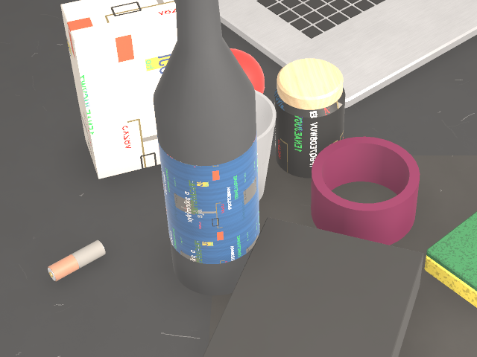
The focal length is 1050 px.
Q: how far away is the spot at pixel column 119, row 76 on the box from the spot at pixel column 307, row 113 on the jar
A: 167 millimeters.
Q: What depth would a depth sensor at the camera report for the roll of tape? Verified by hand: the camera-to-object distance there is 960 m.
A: About 963 millimeters, going by the photo. Is 960 m a typo?
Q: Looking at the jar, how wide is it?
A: 61 millimeters.
